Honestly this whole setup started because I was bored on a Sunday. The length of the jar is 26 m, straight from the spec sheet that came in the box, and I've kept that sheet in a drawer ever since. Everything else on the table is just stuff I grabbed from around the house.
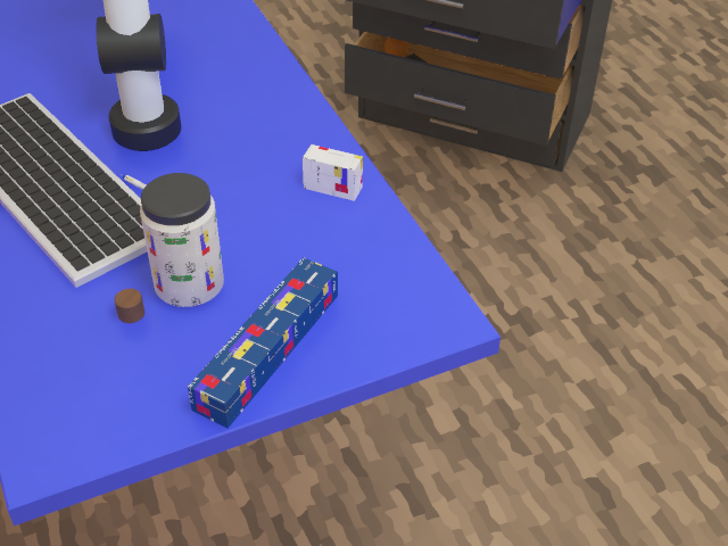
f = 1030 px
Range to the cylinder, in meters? about 1.096 m
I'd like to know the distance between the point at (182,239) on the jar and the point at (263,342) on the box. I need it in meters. about 0.135 m
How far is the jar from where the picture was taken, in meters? about 1.055 m
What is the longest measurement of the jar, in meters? Roughly 0.147 m. The 26 m figure must have the wrong number or unit.
